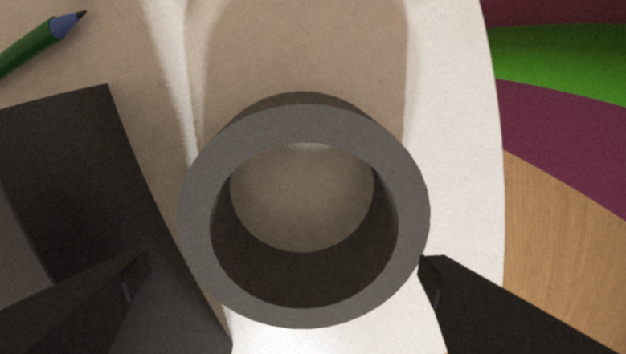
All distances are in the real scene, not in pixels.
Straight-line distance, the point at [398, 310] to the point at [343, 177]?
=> 10.4 centimeters
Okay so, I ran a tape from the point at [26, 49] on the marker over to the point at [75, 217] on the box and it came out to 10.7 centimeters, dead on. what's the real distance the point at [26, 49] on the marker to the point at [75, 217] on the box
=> 10.7 centimeters
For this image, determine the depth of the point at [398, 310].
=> 21 centimeters
